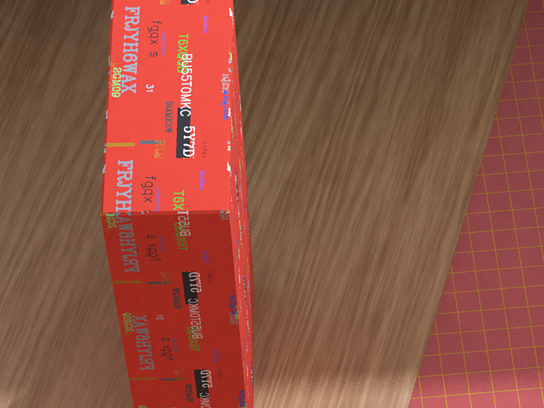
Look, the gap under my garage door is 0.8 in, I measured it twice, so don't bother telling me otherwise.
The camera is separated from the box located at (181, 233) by 26.4 in.
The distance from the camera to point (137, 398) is 29.6 in.
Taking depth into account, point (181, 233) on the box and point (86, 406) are 6.9 in apart.
